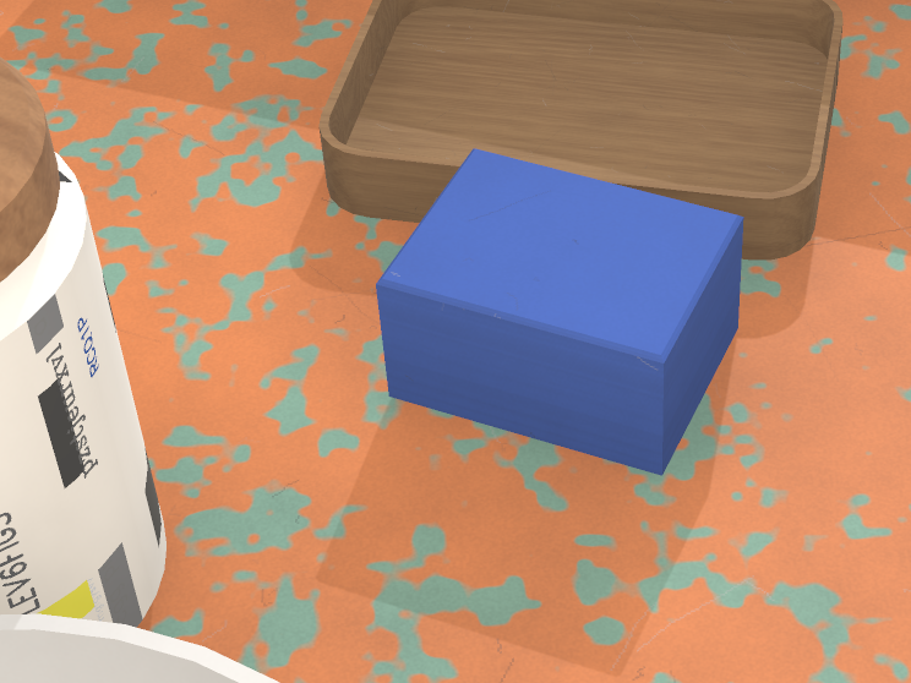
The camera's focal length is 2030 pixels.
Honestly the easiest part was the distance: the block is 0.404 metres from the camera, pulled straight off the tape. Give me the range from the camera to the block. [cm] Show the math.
Distance ≈ 40.4 cm (from the question)
So the depth is 40.4 cm.
